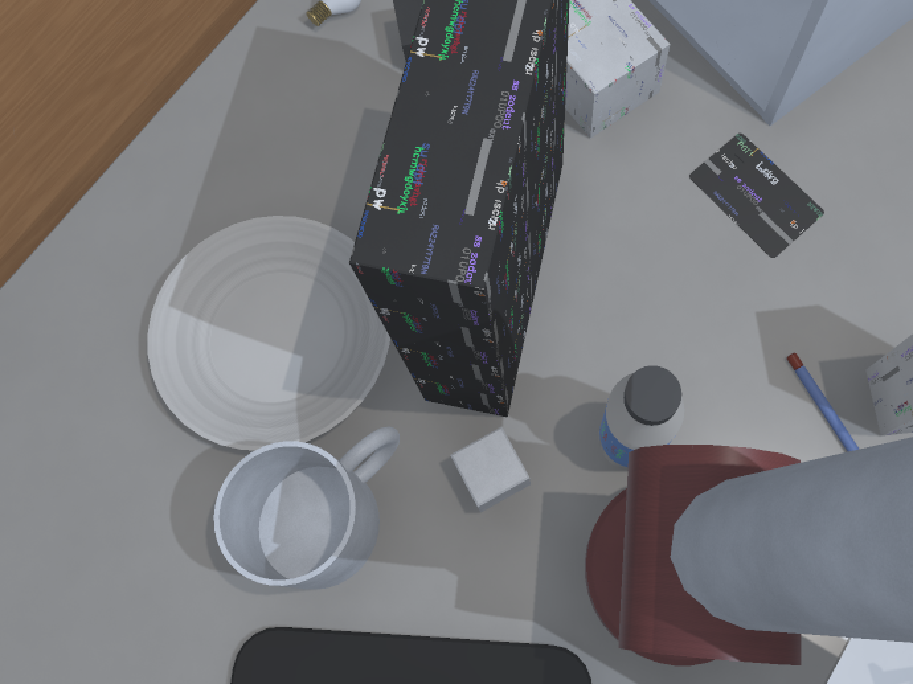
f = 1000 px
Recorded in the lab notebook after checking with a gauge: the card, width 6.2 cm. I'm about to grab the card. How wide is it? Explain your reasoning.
Physical span = 6.2 cm (your figure)
So the width is 6.2 cm.
